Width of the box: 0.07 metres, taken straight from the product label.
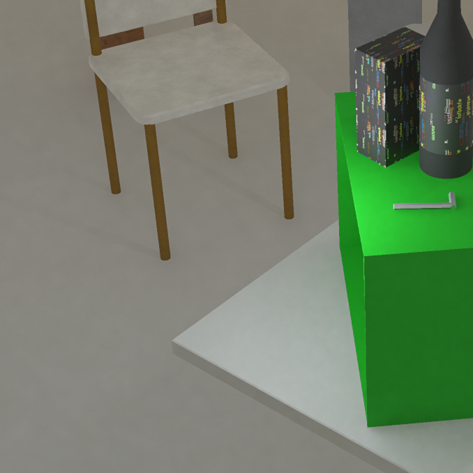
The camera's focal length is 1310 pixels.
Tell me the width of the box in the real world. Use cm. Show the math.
Real span: about 7.0 cm (as stated)
No estimate is needed, so the answer is 7.0 cm.
